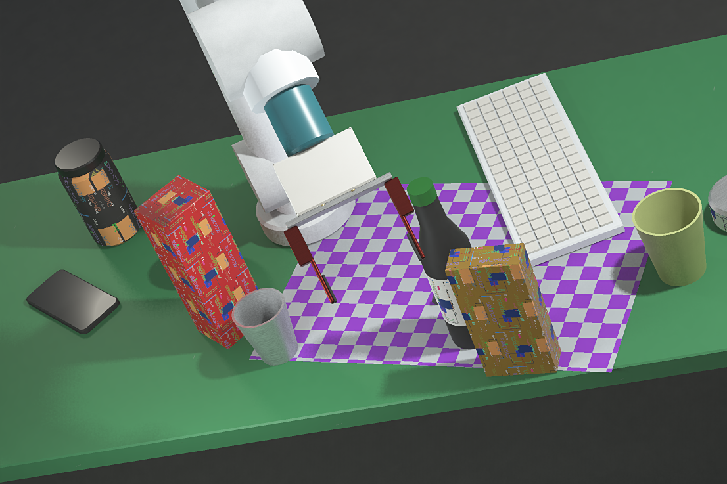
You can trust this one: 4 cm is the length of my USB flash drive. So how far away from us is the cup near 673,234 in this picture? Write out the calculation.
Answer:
True size ≈ 11.2 cm
Opposite edges: (657, 191), (699, 279)
Size in pixels = √((699 − 657)² + (279 − 191)²) = 98 px
Focal length ≈ 1720 px
Depth = focal length × true size ÷ size in pixels = 1720 × 11.2 ÷ 98 = 196.6 cm
